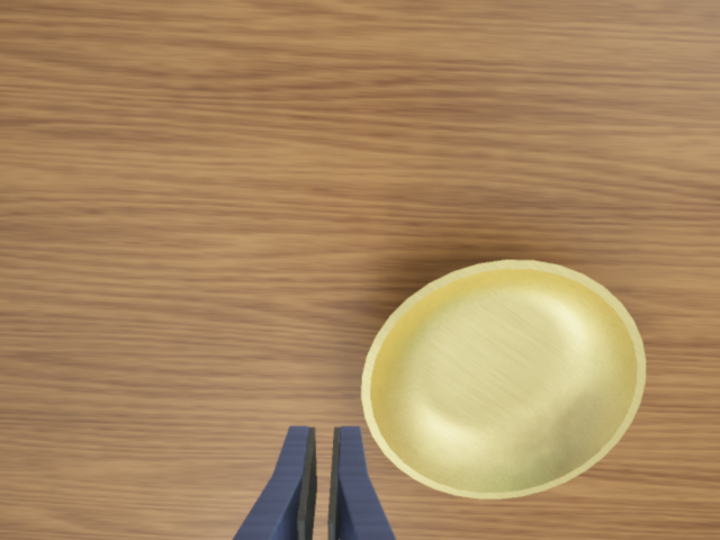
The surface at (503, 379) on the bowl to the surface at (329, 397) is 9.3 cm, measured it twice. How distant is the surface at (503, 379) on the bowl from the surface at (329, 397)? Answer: The stated value is 9.3 cm.
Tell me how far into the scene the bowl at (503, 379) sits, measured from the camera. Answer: That's 31.9 cm.
